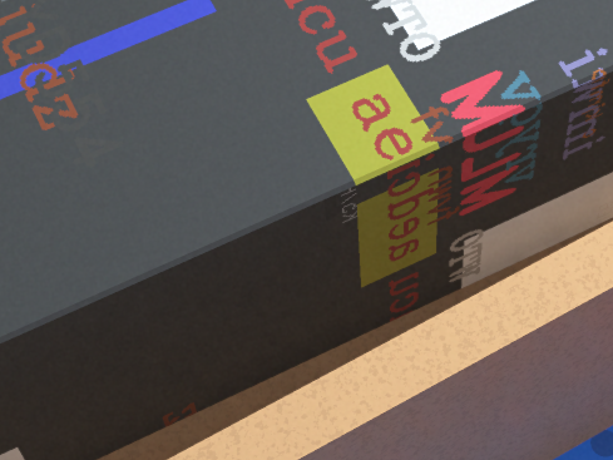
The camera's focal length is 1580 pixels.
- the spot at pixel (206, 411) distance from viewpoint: 34.3 centimeters.
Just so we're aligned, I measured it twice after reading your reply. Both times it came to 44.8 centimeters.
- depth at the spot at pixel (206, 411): 44.8 centimeters.
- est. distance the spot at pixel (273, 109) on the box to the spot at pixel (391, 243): 5.1 centimeters.
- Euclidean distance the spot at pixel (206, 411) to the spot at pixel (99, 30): 11.3 centimeters.
